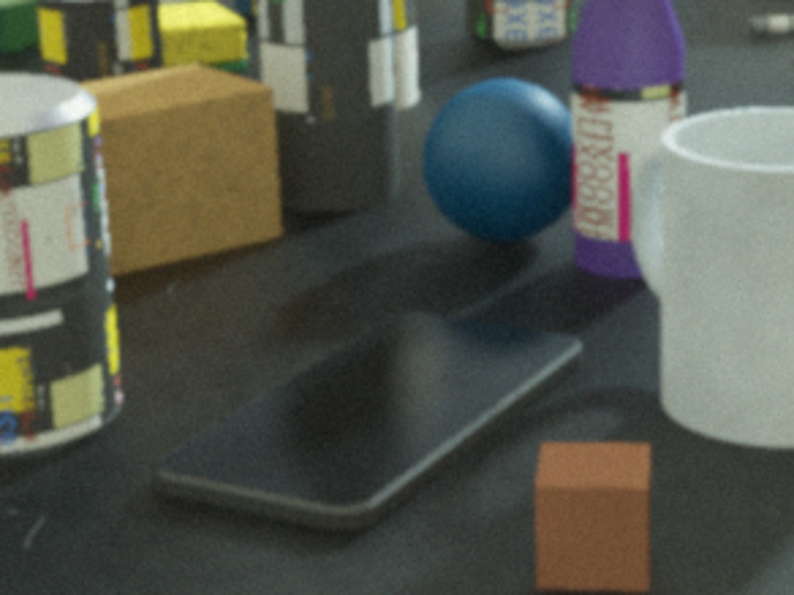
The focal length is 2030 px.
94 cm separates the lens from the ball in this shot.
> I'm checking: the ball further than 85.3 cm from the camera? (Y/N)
Y
